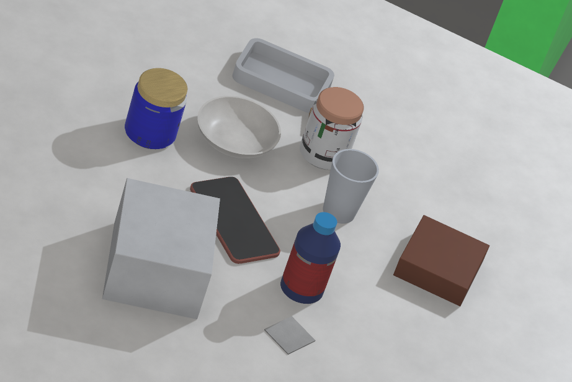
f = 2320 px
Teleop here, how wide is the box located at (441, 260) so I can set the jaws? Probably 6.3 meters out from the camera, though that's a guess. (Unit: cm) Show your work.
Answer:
Depth ≈ 322.6 cm
Endpoints: (407, 244), (475, 276)
Size in pixels = √((475 − 407)² + (276 − 244)²) = 75 px
Actual size = depth × size in pixels / focal length = 322.6 × 75 / 2320 = 10.4 cm
